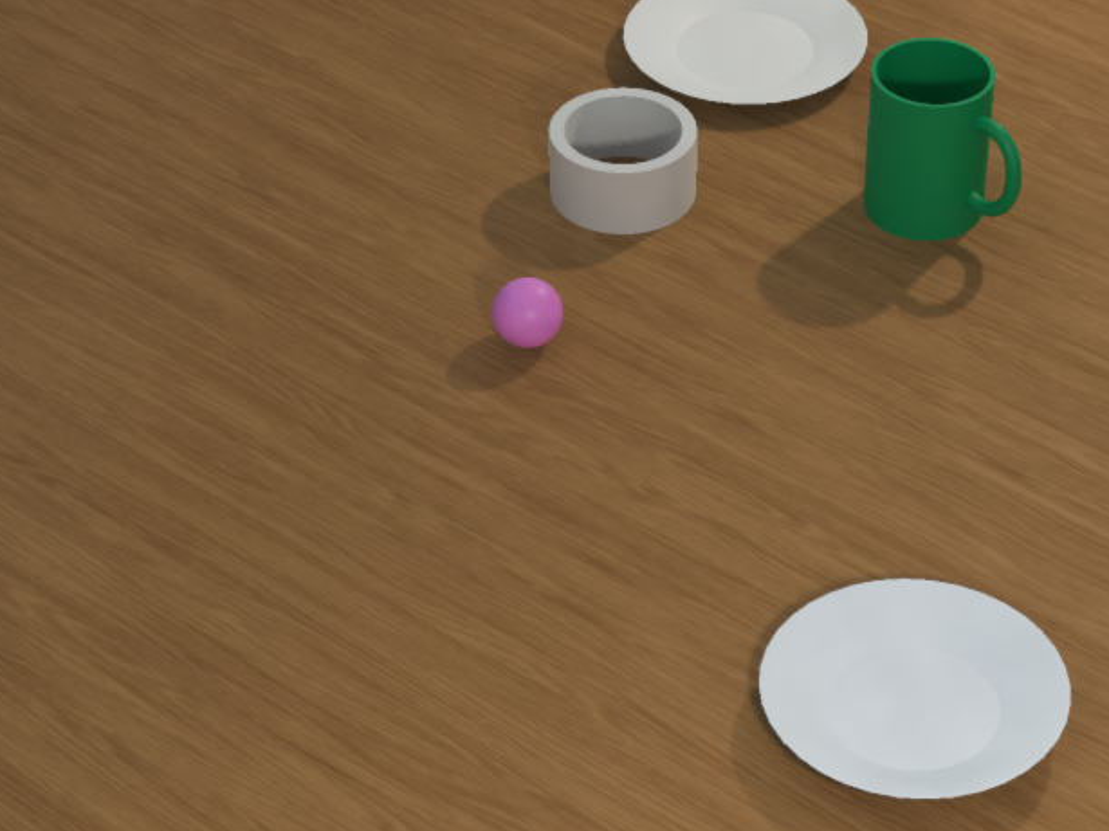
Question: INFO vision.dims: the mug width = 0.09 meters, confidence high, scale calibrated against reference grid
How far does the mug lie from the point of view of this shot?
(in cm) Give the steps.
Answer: Actual size ≈ 9.0 cm, as given
Endpoints: (868, 139), (1012, 139)
Apparent size = 1012 - 868 = 144 px
Focal length ≈ 3230 px
Distance = focal length × actual size / apparent size = 3230 × 9.0 / 144 = 201.9 cm
